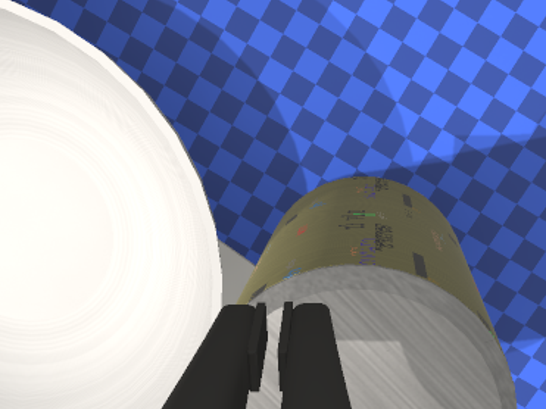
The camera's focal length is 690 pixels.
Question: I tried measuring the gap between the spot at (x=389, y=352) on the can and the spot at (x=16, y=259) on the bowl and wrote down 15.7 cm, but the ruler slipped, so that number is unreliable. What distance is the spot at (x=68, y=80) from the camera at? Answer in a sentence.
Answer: The spot at (x=68, y=80) sits about 24.4 cm away.

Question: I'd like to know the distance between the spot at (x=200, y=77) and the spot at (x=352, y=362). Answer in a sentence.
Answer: The distance is about 13.9 cm.

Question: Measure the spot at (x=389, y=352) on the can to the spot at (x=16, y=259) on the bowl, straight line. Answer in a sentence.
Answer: They're about 17.7 cm apart.

